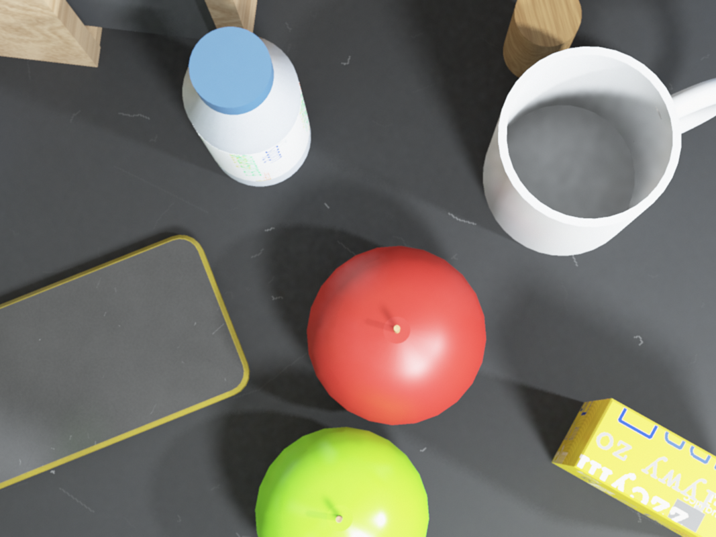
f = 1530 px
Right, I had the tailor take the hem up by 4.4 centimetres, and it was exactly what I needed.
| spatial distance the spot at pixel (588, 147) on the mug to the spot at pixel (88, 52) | 22 centimetres |
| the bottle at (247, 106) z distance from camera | 56 centimetres |
